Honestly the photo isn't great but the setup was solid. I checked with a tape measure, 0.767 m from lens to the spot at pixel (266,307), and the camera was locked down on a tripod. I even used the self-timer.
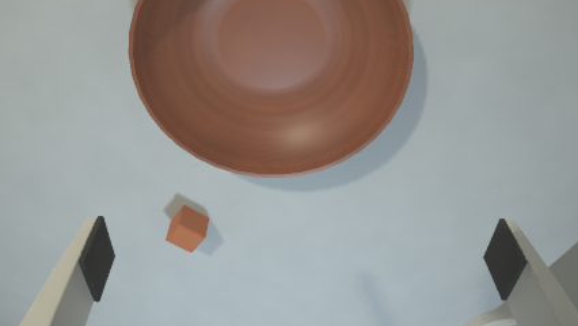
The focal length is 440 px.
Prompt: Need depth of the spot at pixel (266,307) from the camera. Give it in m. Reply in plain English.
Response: That's 0.767 m.

